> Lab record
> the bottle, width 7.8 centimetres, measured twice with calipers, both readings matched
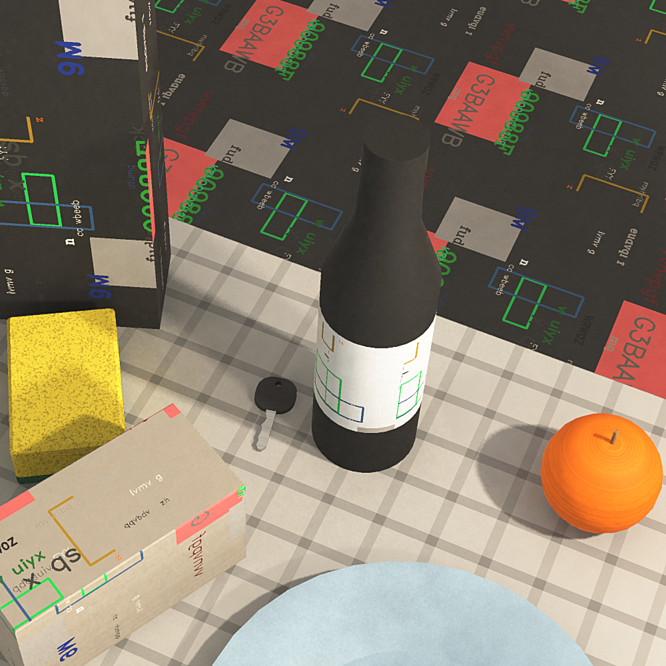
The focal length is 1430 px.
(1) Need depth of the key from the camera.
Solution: 110 centimetres
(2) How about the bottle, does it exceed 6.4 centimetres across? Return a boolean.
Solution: True
